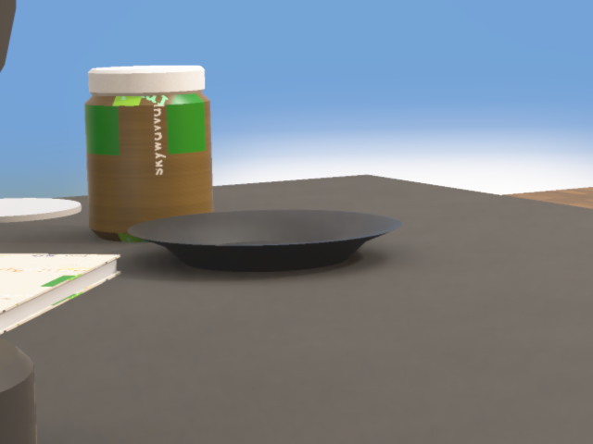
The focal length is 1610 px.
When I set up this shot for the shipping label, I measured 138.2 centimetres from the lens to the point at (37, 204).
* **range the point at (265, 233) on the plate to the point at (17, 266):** 21.1 centimetres
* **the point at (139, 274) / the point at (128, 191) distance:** 14.7 centimetres
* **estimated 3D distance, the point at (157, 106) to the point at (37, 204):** 26.8 centimetres
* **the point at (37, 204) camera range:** 138.2 centimetres
